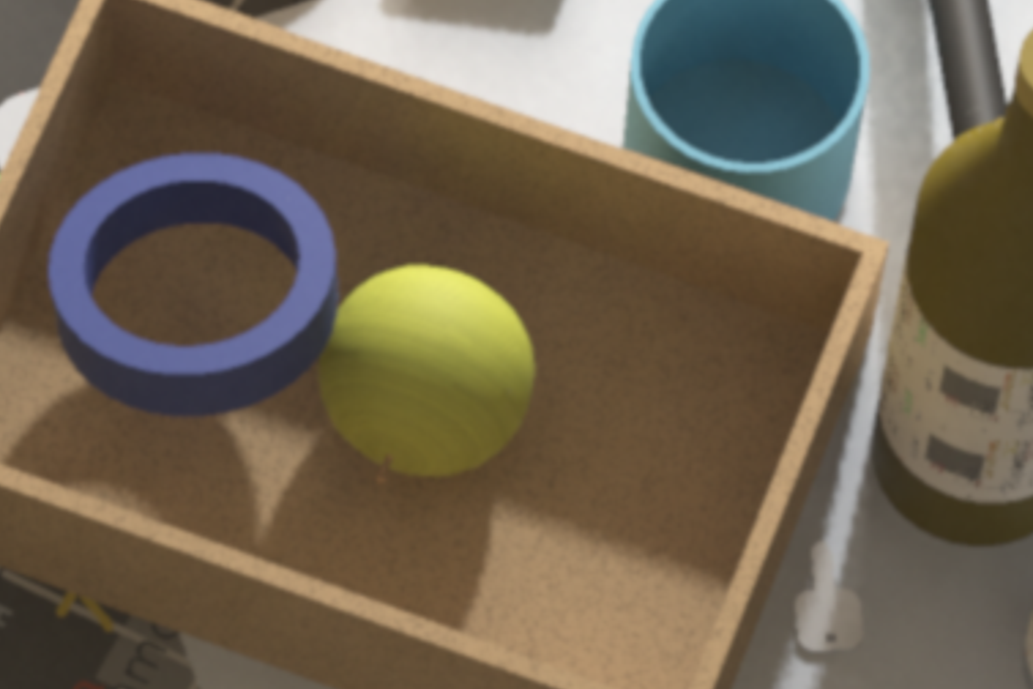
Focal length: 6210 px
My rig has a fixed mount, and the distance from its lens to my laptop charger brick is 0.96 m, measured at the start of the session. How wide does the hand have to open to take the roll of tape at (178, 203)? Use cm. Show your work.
Distance ≈ 216.2 cm
Edges: (50, 284), (334, 284)
Span in pixels = 334 - 50 = 284 px
Actual span = distance × span in pixels / focal length = 216.2 × 284 / 6210 = 9.9 cm
